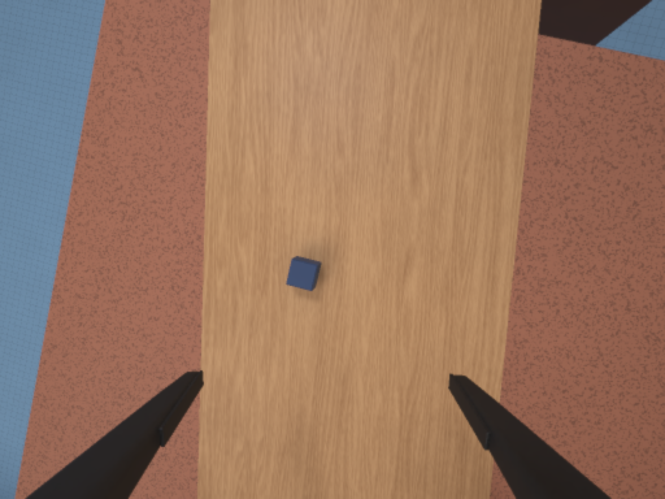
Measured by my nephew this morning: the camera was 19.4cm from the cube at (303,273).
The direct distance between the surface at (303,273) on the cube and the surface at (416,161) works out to 9.9cm.
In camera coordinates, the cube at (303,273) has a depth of 19.4cm.
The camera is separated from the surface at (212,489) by 23cm.
